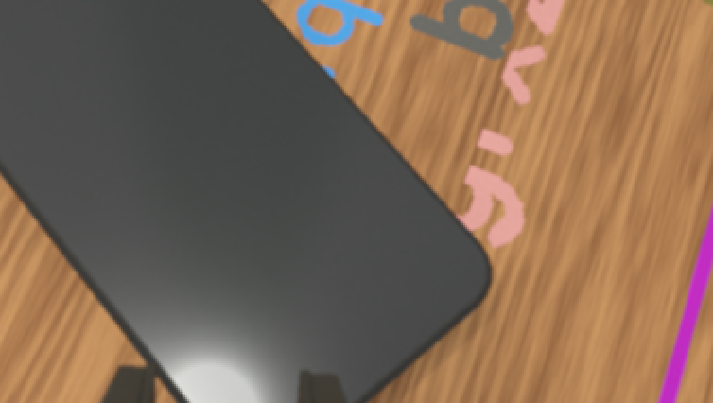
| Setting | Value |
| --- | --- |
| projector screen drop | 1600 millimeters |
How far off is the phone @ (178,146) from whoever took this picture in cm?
21.4
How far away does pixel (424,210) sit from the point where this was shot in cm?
21.7
